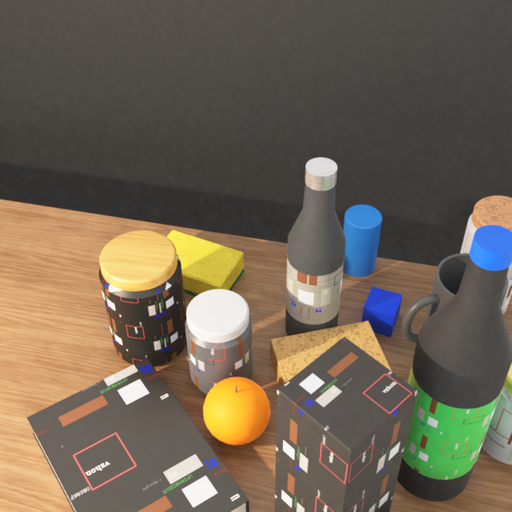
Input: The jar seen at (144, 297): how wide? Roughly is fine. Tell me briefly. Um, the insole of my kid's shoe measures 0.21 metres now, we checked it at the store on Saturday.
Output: 0.08 metres or so.
